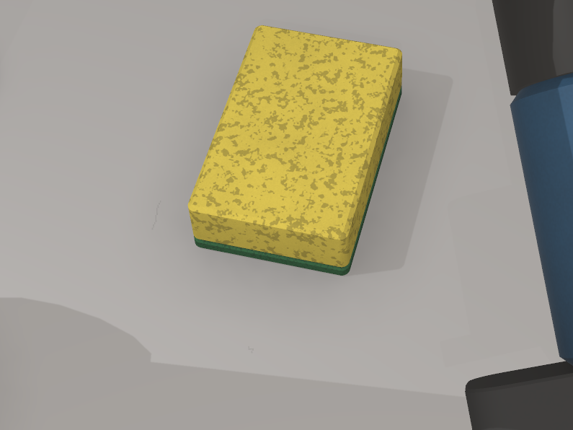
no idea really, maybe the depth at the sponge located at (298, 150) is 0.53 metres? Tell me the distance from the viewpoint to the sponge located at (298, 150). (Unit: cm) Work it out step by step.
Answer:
Real span ≈ 7.7 cm
Edges: (219, 124), (378, 171)
Span in pixels = √((378 − 219)² + (171 − 124)²) = 166 px
Focal length ≈ 1480 px
Depth = focal length × real span ÷ span in pixels = 1480 × 7.7 ÷ 166 = 68.7 cm
